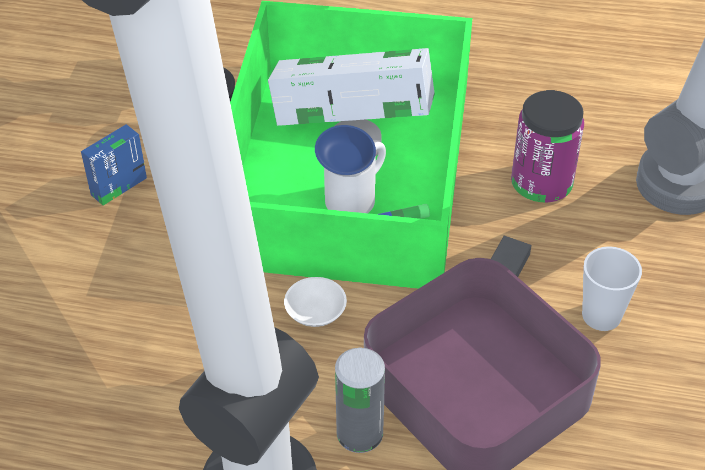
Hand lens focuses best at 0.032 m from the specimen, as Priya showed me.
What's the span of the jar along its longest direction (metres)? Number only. 0.15
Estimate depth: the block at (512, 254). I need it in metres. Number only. 1.57
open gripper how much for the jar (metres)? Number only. 0.08
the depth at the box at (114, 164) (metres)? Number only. 1.62
